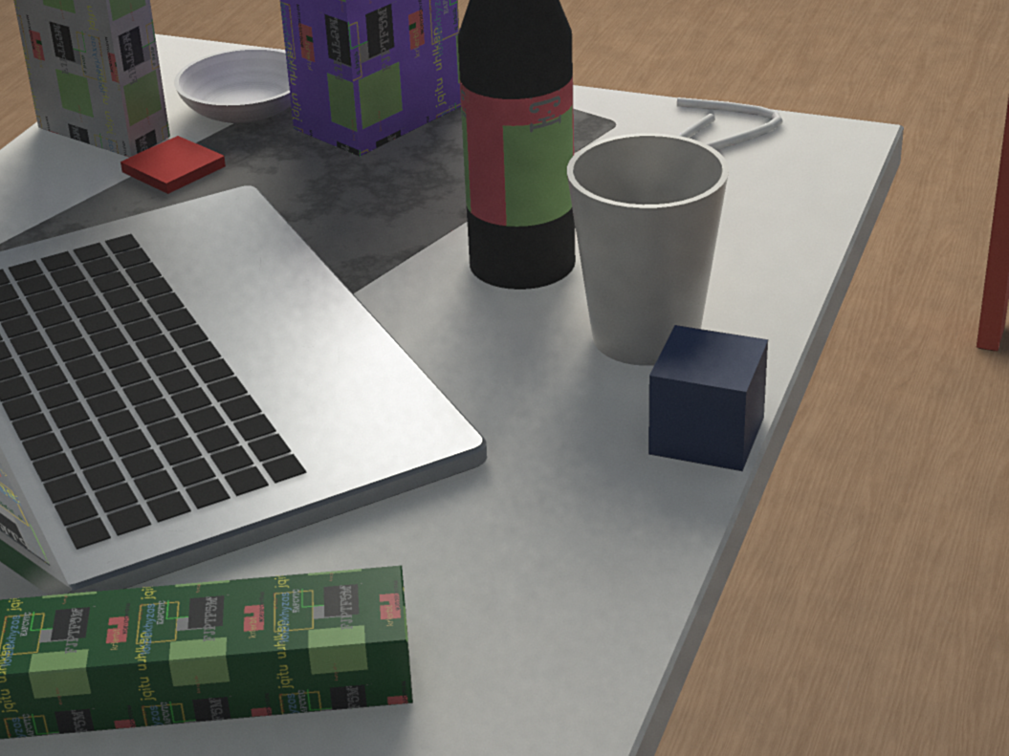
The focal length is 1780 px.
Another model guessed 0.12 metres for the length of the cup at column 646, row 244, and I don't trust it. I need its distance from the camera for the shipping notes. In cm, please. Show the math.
Actual span ≈ 11.8 cm
Endpoints: (615, 359), (654, 133)
Span in the image = √((654 - 615)² + (359 - 133)²) = 229 px
Distance from the camera = focal length · actual span / span in the image = 1780 · 11.8 / 229 = 91.7 cm
